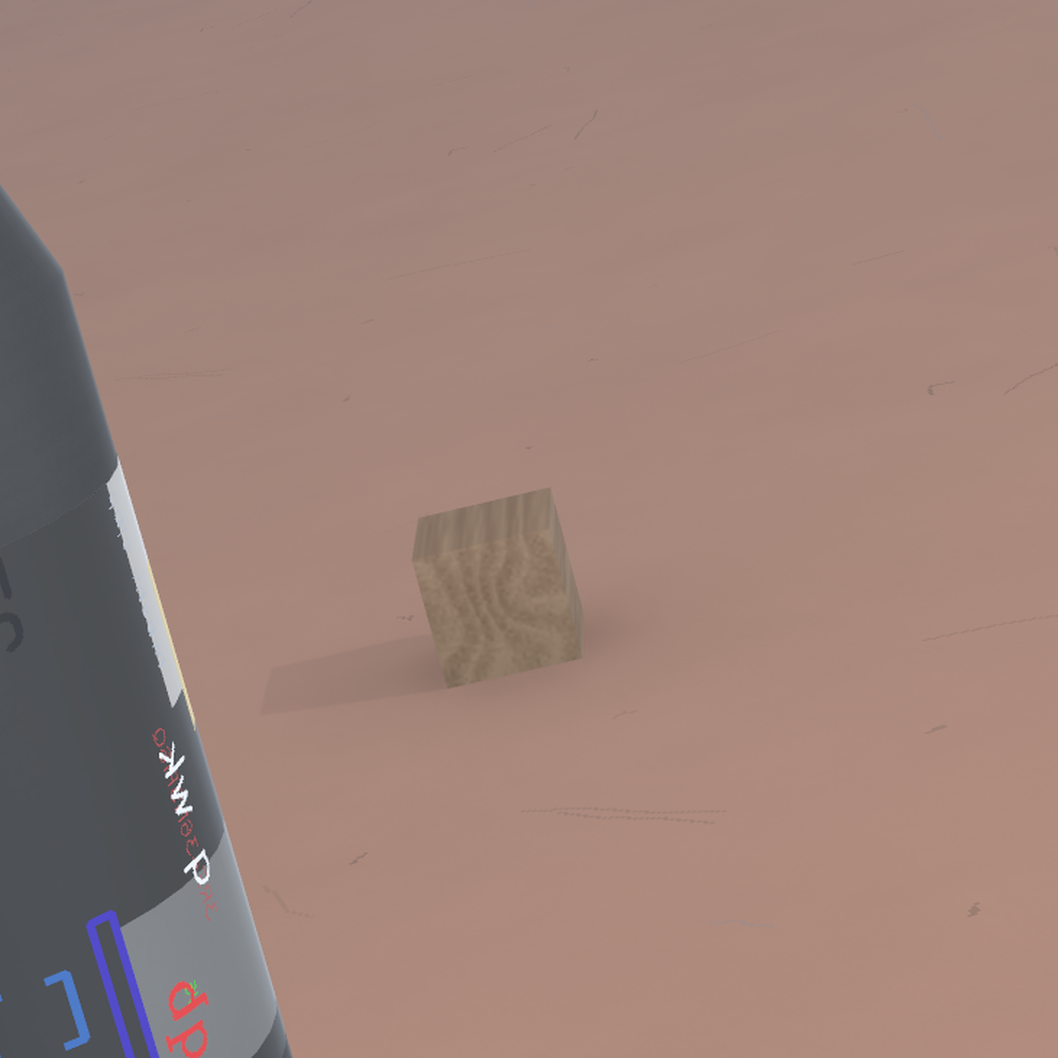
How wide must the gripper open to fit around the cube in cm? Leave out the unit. 2.7
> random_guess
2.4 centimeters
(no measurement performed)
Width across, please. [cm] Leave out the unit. 2.7
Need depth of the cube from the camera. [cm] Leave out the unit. 69.2
